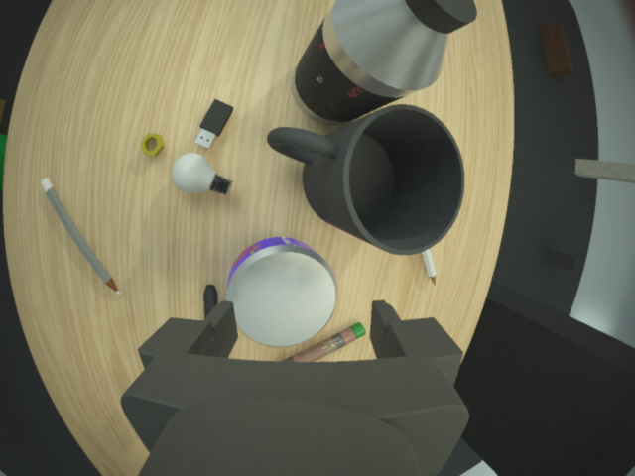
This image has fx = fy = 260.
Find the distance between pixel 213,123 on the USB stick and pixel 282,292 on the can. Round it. Around 13 centimetres
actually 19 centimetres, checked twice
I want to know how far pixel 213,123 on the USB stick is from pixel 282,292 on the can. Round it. 19 centimetres
